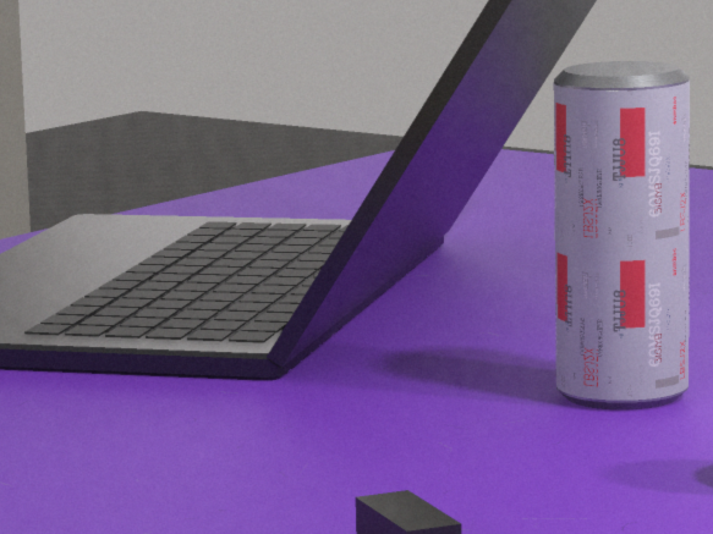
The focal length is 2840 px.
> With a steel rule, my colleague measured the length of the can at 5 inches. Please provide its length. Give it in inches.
5 inches.
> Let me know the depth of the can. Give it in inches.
40 inches.
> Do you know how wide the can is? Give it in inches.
2 inches.
